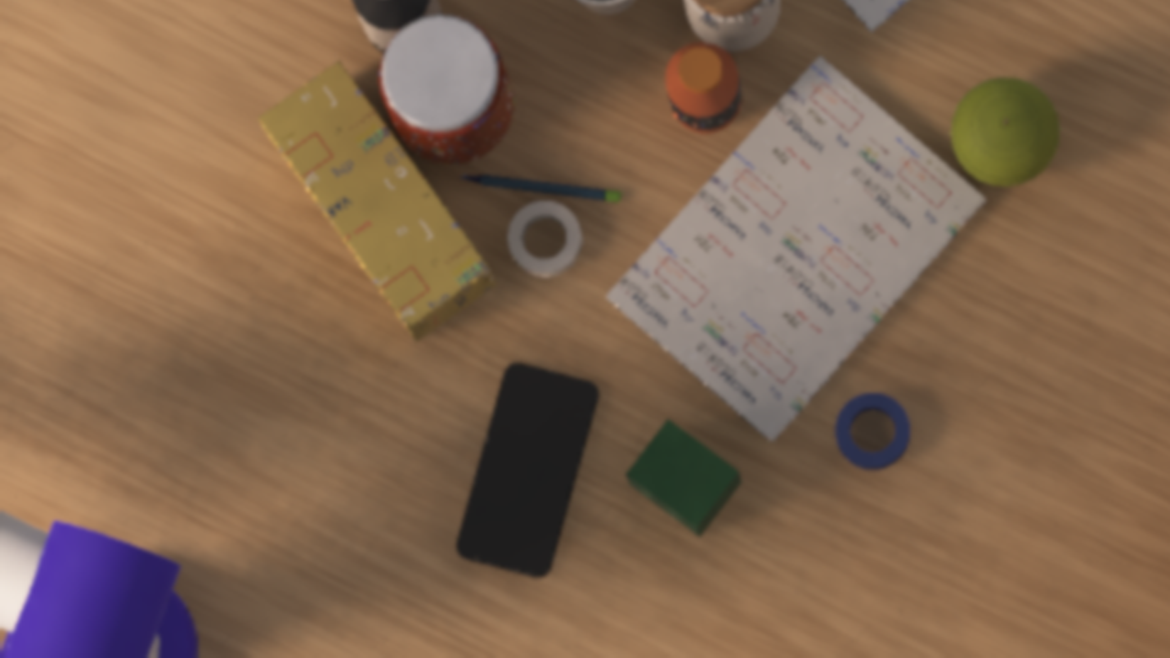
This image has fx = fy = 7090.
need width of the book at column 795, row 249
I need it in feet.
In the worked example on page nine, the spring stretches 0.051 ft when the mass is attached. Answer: Roughly 0.5 ft
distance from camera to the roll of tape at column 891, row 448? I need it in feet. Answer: Roughly 16.2 ft
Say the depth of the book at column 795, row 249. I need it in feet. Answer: Roughly 16.3 ft
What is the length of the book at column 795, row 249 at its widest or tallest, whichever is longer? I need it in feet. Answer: Roughly 0.7 ft
